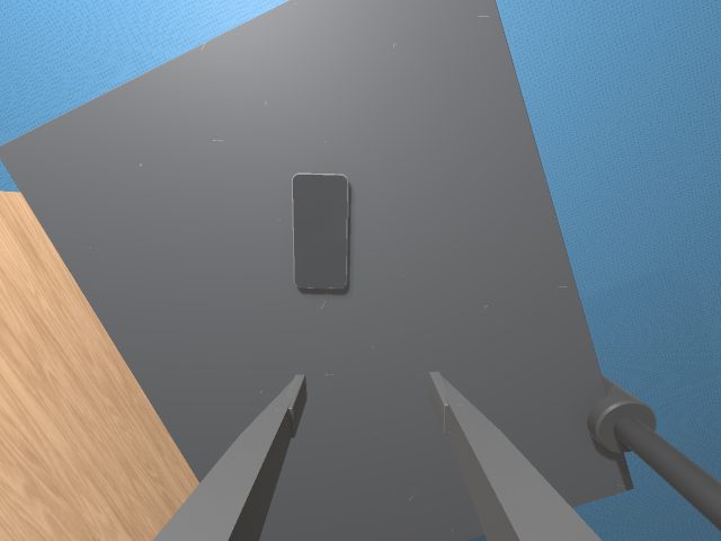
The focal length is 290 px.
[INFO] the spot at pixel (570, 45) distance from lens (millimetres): 1004
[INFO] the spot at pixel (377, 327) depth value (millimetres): 437
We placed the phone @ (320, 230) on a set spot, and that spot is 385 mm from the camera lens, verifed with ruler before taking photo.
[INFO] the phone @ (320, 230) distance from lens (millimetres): 385
